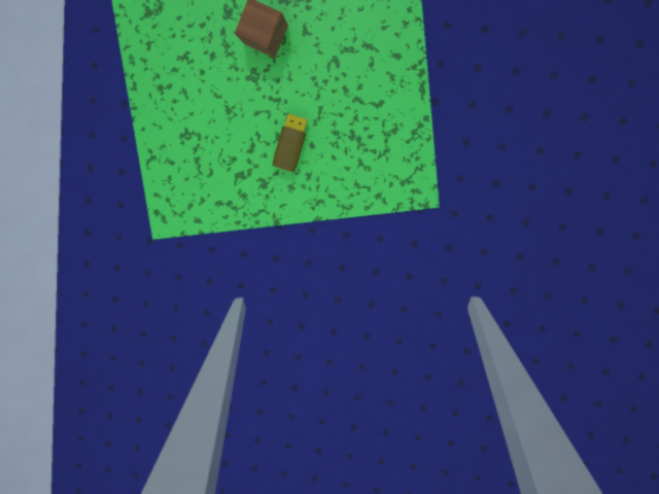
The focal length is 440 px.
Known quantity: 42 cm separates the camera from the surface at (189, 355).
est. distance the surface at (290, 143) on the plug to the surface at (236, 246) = 10.7 cm
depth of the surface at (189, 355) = 42 cm
